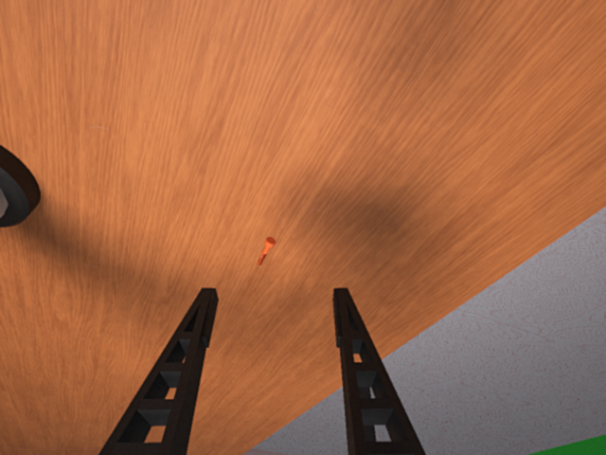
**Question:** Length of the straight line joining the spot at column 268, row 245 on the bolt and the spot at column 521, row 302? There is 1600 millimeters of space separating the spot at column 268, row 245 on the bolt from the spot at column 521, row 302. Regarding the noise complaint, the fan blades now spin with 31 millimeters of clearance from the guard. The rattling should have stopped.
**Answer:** No need to estimate: it's 1600 millimeters.

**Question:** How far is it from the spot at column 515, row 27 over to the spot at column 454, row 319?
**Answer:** It comes to 1640 millimeters.

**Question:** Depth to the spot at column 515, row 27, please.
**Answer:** 152 millimeters.

